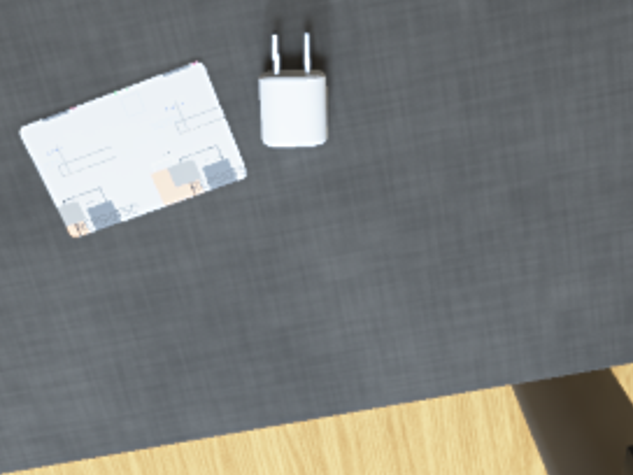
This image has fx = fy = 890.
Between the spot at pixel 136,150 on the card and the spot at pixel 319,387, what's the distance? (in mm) 145 millimeters
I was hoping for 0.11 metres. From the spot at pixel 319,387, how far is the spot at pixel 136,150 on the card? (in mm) 145 millimeters
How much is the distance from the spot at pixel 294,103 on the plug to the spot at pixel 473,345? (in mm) 149 millimeters
